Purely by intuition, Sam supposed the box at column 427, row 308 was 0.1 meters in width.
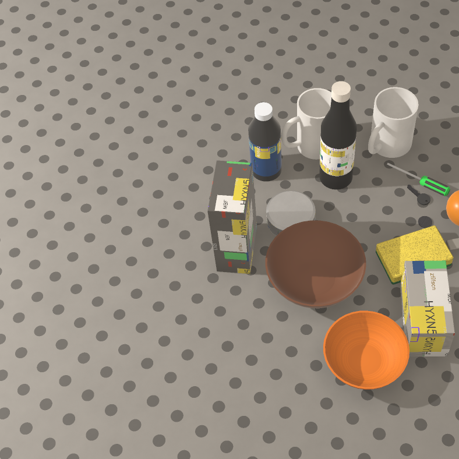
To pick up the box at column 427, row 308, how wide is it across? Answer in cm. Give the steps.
Distance from the camera ~ 132.9 cm
Endpoints: (402, 310), (450, 306)
Size in pixels = sqrt((450 - 402)**2 + (310 - 306)**2) = 48 px
Focal length ~ 870 px
True size = distance from the camera * size in pixels / focal length = 132.9 * 48 / 870 = 7.3 cm
